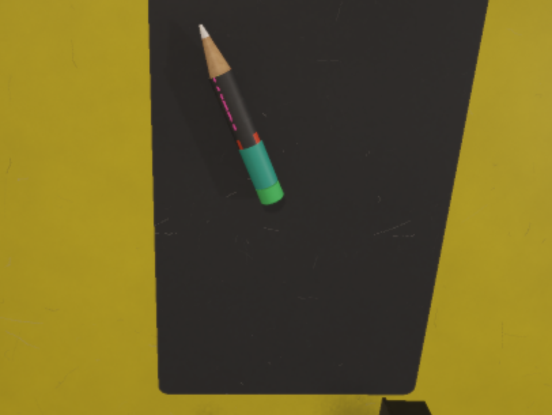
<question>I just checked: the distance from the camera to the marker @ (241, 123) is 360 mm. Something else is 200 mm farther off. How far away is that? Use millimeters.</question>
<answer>That would be 560 mm.</answer>
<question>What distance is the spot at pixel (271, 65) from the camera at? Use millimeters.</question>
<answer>The depth is 367 mm.</answer>
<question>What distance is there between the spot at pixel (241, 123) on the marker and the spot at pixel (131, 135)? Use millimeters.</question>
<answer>I get 78 mm.</answer>
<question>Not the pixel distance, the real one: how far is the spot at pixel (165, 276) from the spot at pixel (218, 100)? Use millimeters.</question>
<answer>142 mm</answer>
